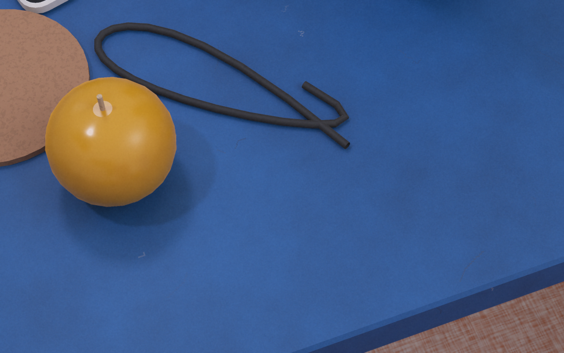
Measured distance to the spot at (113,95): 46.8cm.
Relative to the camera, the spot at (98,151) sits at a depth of 45.9cm.
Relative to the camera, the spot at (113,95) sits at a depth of 46.8cm.
